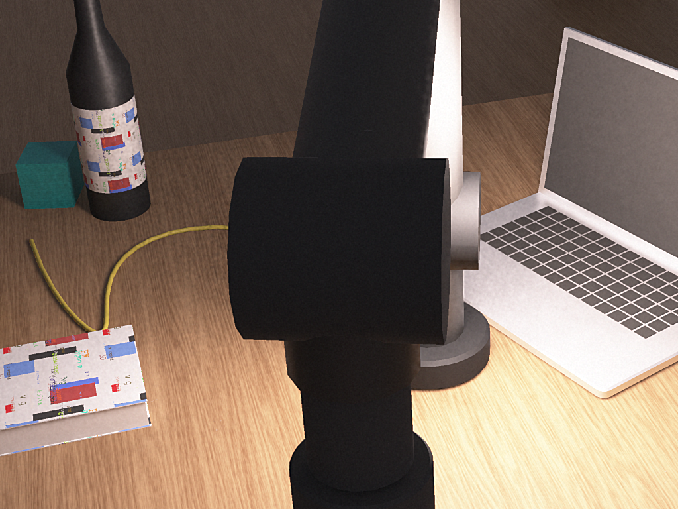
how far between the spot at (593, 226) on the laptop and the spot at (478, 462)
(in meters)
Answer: They're about 0.425 m apart.
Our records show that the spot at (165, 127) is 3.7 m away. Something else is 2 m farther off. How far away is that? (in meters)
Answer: That comes to 5.7 m.
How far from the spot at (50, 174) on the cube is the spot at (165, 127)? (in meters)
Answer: It comes to 2.058 m.
